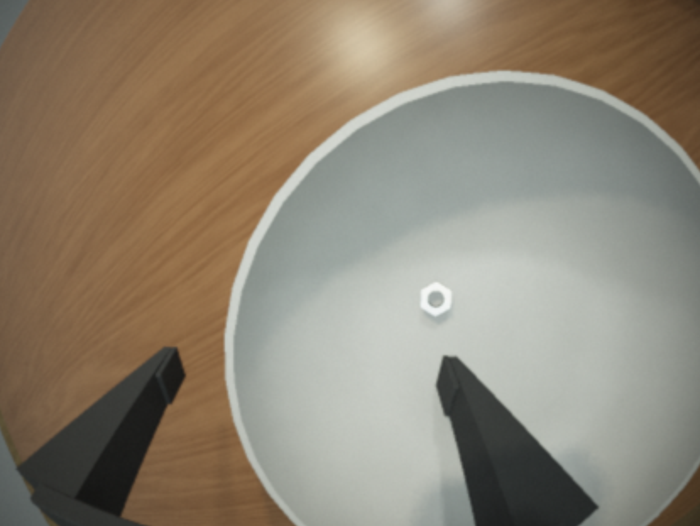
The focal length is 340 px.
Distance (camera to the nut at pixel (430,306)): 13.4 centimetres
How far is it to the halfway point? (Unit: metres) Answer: Going by the figure you gave, it's 0.067 meters.
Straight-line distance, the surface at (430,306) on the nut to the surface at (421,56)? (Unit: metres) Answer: I get 0.116 meters.
